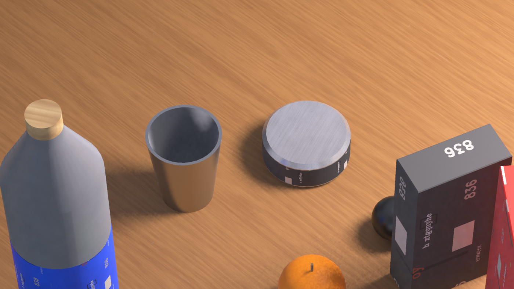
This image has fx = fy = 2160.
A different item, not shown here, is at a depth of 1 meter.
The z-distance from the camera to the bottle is 1.8 meters.
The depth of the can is 2.1 meters.
